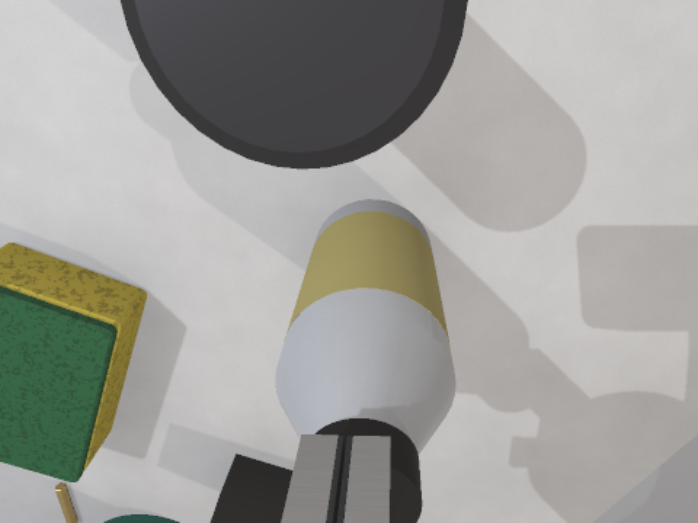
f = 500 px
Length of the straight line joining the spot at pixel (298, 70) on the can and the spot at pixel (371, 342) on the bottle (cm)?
Approx. 8.1 cm
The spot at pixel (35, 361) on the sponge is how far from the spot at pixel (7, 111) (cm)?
Approx. 10.9 cm
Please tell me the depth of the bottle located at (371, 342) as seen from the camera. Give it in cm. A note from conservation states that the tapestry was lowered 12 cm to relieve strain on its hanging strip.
Approx. 13.8 cm
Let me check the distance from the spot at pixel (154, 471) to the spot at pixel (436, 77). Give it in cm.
Approx. 31.5 cm
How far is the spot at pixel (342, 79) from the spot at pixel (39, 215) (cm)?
Approx. 21.8 cm
